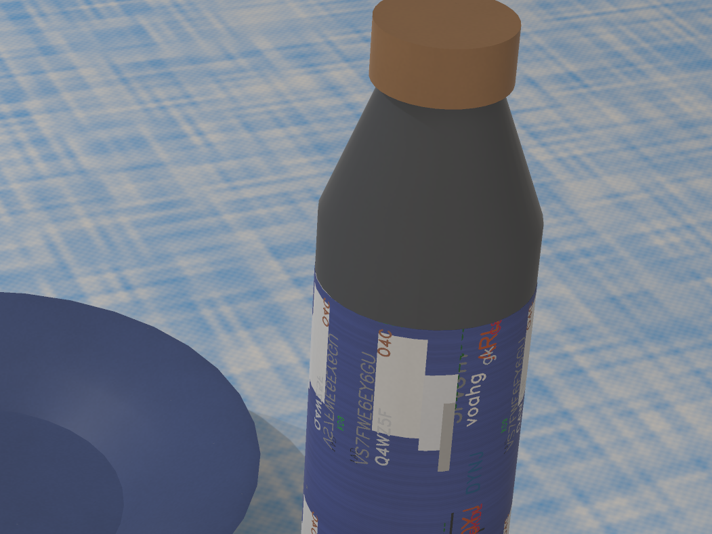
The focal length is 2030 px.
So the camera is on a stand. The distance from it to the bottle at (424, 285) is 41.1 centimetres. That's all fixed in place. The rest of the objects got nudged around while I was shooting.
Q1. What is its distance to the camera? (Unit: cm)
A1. 41.1 centimetres.

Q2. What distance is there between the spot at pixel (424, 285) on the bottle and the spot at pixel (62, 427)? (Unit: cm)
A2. ~14.8 centimetres.

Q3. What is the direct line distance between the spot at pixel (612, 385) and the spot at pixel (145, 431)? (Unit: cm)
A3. ~13.3 centimetres.

